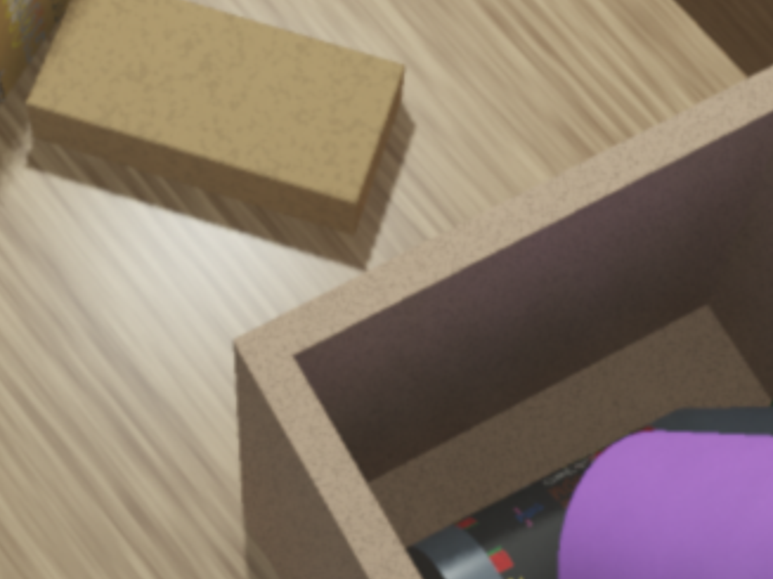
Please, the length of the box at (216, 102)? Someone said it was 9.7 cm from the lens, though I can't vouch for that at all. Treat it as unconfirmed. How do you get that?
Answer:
Distance from the camera ≈ 88.6 cm
Edges: (50, 50), (380, 150)
Size in the image = √((380 − 50)² + (150 − 50)²) = 345 px
Focal length ≈ 2390 px
True size = distance from the camera × size in the image ÷ focal length = 88.6 × 345 ÷ 2390 = 12.8 cm
